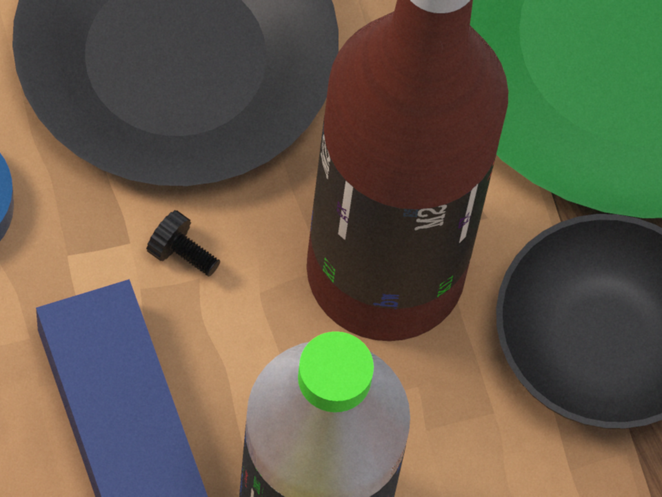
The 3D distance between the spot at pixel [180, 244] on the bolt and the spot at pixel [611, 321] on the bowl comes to 0.7 ft.
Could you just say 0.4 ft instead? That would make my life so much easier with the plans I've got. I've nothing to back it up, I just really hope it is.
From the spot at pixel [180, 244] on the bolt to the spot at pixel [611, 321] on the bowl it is 0.7 ft.
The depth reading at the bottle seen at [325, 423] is 4.2 ft.
